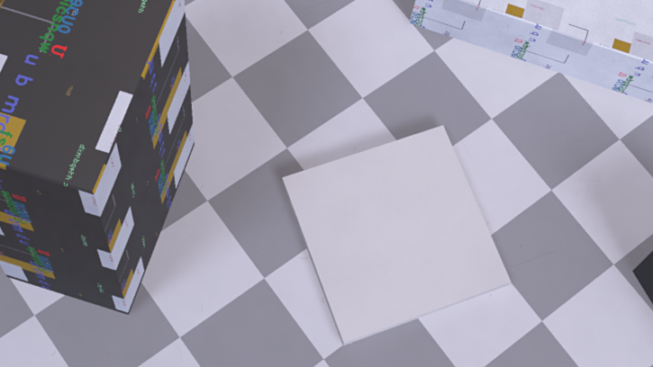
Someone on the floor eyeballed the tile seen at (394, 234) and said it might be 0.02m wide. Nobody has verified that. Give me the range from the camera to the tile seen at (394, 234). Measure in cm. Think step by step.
Actual span ≈ 8.8 cm
Endpoints: (312, 261), (476, 201)
Span in pixels = √((476 - 312)² + (261 - 201)²) = 175 px
Focal length ≈ 1270 px
Distance from the camera = focal length × actual span / span in pixels = 1270 × 8.8 / 175 = 63.9 cm
